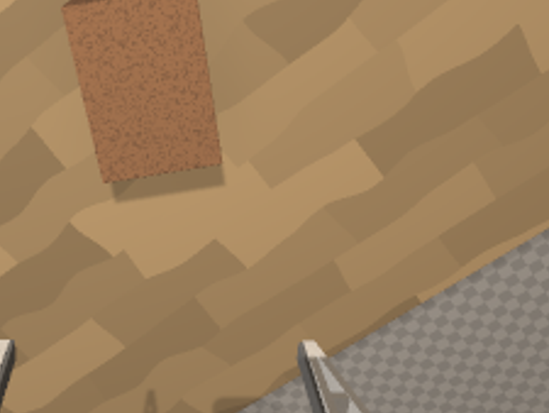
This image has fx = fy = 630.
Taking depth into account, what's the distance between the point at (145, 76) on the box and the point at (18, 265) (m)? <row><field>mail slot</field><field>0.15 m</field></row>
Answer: 0.233 m
